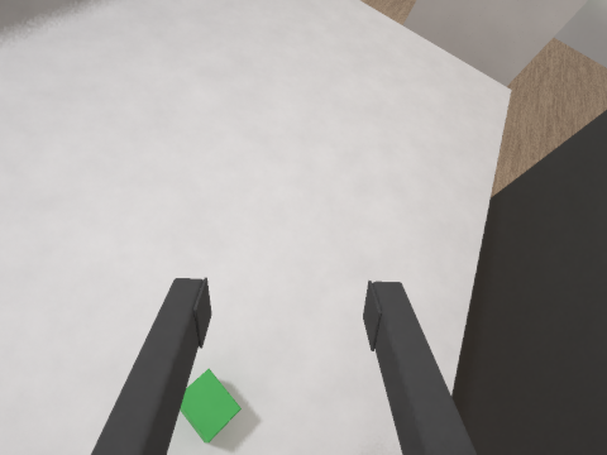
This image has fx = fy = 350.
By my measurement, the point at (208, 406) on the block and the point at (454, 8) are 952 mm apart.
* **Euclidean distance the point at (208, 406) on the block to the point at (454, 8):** 952 mm
